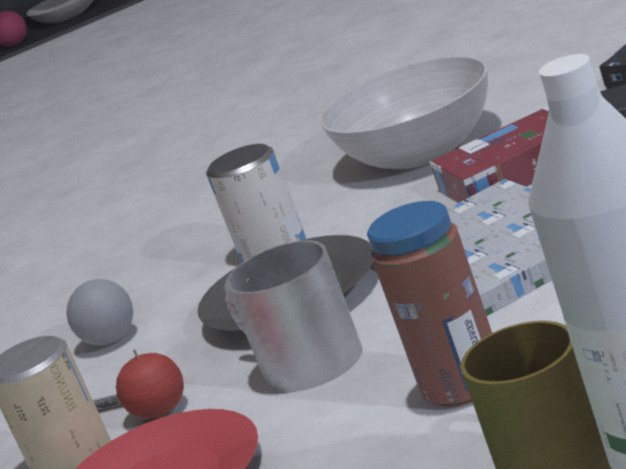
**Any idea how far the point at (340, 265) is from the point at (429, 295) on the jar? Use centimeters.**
~36 centimeters

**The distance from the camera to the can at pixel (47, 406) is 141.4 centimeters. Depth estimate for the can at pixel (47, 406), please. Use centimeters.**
141.4 centimeters

